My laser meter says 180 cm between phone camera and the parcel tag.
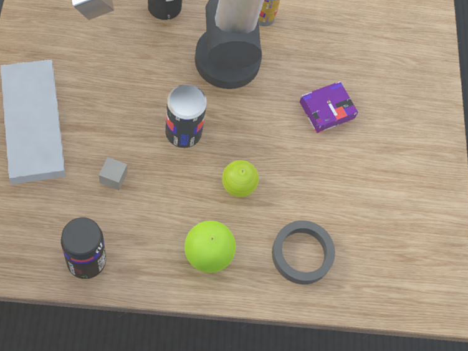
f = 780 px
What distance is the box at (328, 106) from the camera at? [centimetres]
about 143 cm
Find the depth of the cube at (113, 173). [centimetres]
about 131 cm
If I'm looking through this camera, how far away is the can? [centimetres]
about 128 cm
